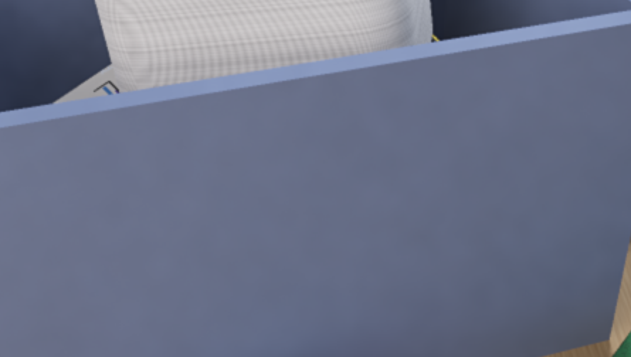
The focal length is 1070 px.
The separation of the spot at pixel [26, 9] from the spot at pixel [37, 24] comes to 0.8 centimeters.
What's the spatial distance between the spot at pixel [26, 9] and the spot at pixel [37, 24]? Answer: It's 0.8 centimeters, as stated.
